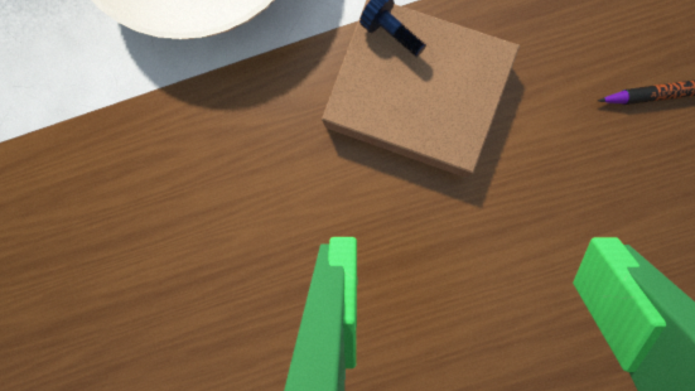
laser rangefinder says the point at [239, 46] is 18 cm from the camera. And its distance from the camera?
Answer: 18 cm
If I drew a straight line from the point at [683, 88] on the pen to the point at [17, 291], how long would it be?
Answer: 29.2 cm
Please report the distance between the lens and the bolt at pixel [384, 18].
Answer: 15 cm
